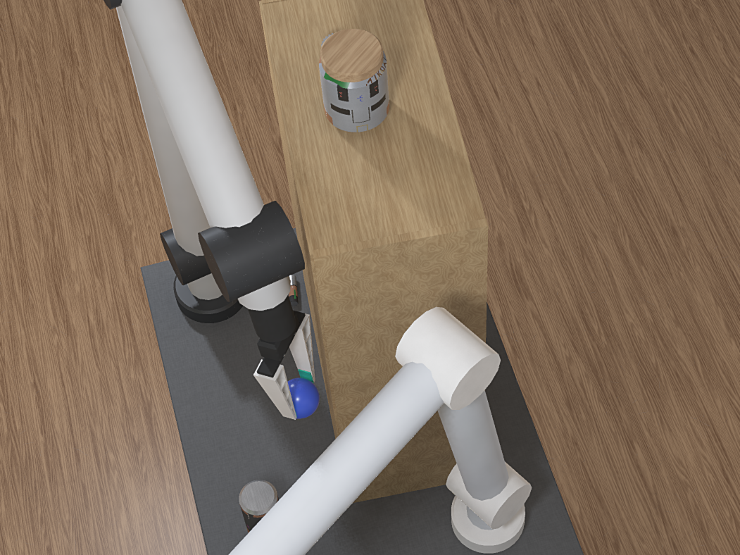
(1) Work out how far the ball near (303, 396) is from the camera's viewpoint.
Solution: approx. 1.96 m
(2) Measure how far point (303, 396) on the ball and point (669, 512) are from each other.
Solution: approx. 1.39 m
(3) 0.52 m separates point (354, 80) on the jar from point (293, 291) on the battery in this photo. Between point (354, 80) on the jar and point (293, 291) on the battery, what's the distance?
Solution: 0.52 m
